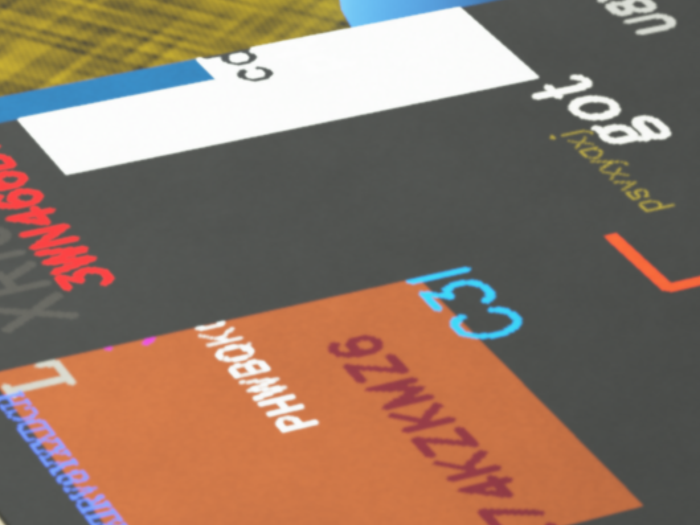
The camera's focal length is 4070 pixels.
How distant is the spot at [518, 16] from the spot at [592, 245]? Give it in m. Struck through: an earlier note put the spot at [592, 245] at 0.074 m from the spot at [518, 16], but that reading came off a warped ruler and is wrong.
Approx. 0.059 m.
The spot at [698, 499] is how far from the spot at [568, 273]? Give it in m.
Approx. 0.048 m.
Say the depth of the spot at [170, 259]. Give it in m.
Approx. 0.456 m.
